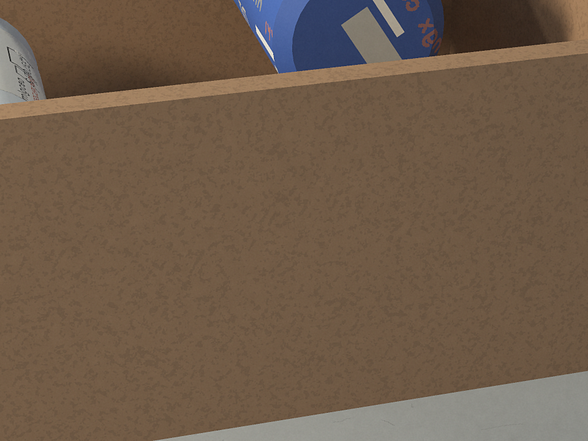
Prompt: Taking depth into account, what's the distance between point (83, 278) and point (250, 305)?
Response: 5.5 cm

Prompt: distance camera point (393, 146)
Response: 47.3 cm

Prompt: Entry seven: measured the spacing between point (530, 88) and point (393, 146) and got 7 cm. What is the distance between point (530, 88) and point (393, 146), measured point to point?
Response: 7 cm

